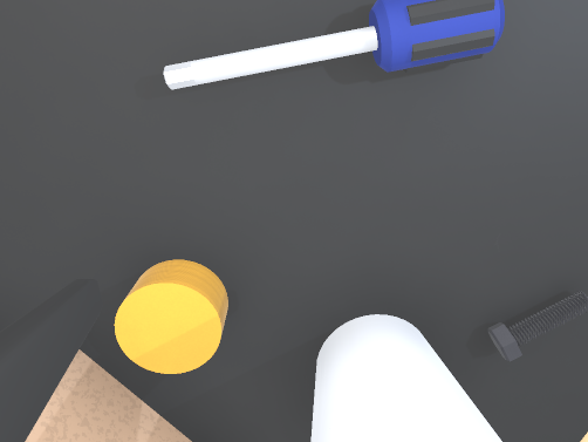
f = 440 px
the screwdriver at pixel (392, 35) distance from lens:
145 mm.
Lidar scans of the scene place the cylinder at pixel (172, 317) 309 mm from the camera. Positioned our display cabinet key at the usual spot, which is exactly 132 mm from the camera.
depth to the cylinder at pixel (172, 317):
309 mm.
